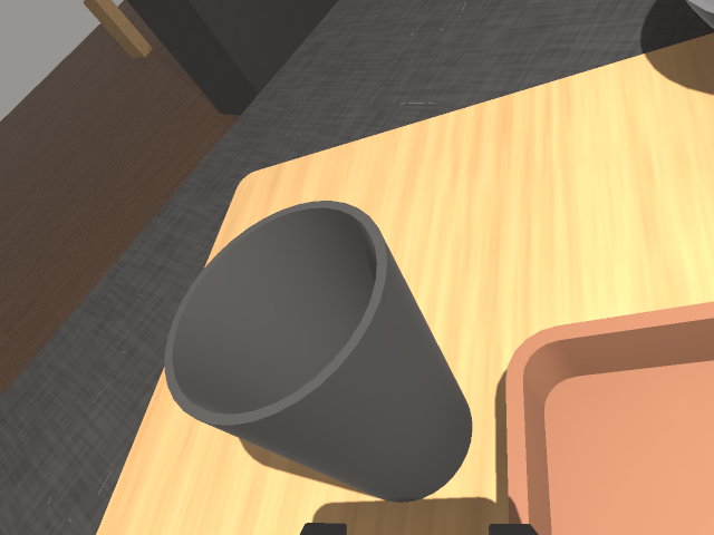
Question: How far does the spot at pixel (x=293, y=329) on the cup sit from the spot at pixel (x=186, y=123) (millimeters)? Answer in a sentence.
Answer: I'd say 2420 mm.

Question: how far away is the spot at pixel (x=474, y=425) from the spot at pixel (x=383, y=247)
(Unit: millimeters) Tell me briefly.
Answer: Straight line: 96 mm.

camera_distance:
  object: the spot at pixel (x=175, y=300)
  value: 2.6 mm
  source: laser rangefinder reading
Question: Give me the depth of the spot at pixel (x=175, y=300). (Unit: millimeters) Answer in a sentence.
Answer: It looks closer to 372 mm, so I'd double-check that 2.6 mm.

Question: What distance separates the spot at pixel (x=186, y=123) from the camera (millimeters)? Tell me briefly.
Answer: Close to 2463 mm.

